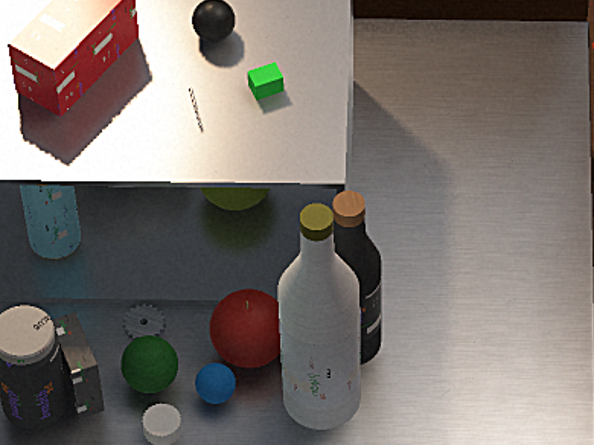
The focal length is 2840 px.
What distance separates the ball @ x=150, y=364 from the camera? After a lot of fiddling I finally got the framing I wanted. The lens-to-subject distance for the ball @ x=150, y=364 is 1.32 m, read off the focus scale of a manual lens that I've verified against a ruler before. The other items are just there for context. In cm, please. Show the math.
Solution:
Distance from the camera ≈ 132.0 cm (from the question)
Answer: 132.0 cm
